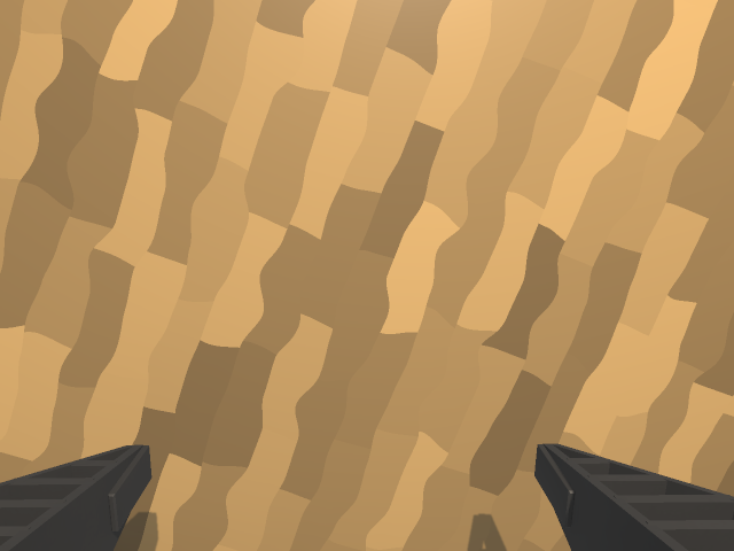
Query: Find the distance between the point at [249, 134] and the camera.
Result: Somewhere near 5.4 in.
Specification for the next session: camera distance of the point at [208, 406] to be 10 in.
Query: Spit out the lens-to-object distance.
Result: Around 5.9 in.
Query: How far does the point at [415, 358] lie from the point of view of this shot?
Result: It's about 6 in away.
